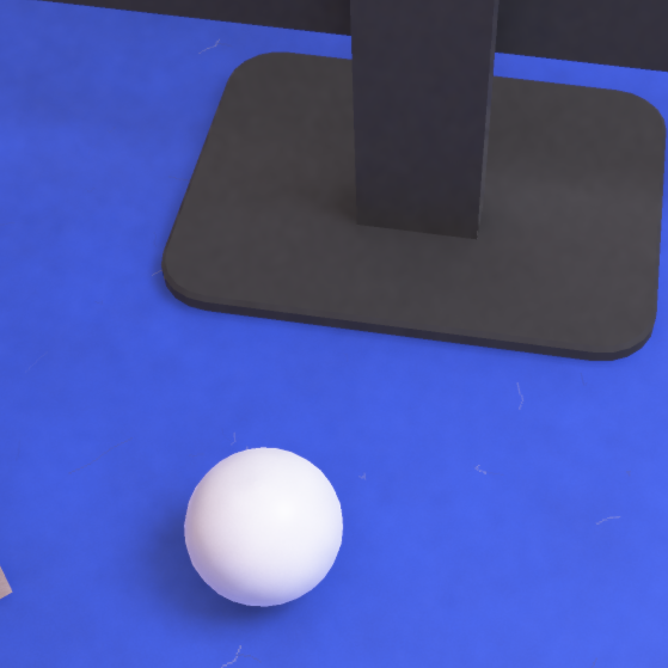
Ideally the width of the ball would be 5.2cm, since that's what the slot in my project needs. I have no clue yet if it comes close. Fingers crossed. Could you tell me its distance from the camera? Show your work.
Physical span: about 5.5 cm
Endpoints: (184, 526), (342, 526)
Apparent span = 342 - 184 = 158 px
Focal length: about 1310 px
Depth = focal length * physical span / apparent span = 1310 * 5.5 / 158 = 45.6 cm
